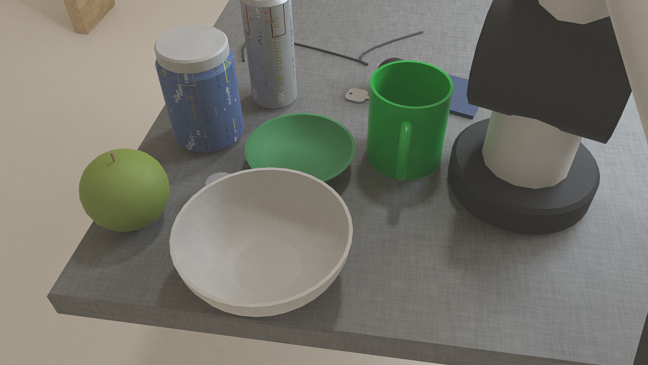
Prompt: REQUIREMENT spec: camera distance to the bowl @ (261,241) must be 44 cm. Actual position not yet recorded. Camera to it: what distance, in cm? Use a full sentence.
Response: The camera sees the bowl @ (261,241) at a depth of 50.9 cm.

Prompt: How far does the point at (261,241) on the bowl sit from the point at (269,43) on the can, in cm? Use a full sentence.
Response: The point at (269,43) on the can and the point at (261,241) on the bowl are 21.6 cm apart.

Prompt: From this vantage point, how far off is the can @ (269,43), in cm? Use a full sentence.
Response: The z-distance from the camera to the can @ (269,43) is 59.1 cm.

